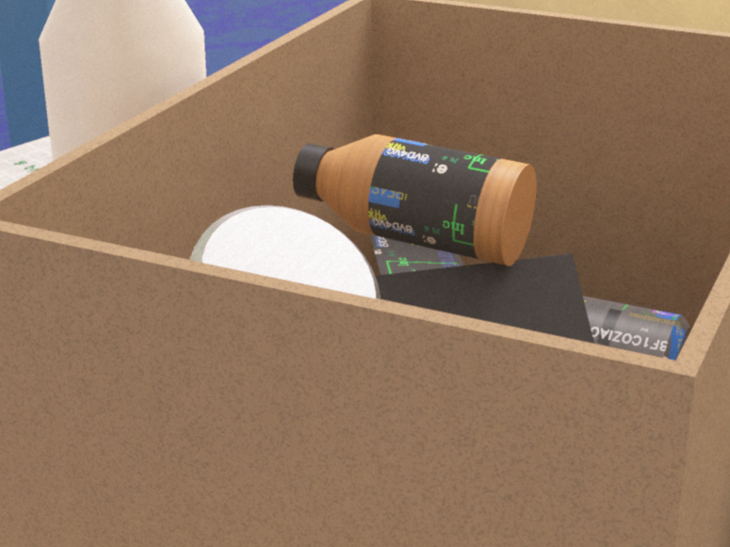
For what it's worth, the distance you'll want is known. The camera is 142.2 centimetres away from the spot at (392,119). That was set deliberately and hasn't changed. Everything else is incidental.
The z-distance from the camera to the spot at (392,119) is 142.2 centimetres.
